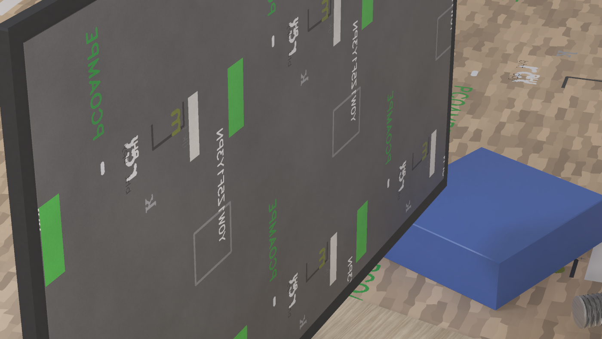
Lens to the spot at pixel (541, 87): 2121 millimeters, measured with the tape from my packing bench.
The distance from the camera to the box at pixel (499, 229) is 1649 millimeters.
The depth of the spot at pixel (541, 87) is 2121 millimeters.
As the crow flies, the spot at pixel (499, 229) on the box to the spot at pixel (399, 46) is 347 millimeters.
